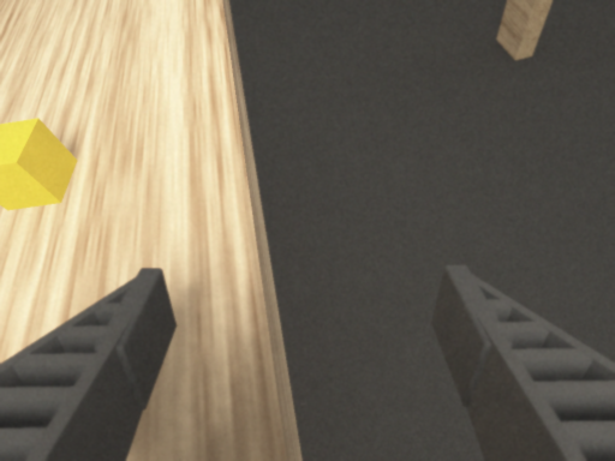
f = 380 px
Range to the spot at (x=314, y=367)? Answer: 82.3 cm
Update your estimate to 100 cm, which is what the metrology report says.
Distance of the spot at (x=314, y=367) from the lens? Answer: 100 cm
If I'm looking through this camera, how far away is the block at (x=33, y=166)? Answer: 17.1 cm
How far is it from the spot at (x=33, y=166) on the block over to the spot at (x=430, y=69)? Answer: 168.6 cm
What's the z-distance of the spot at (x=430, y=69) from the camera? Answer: 159.5 cm
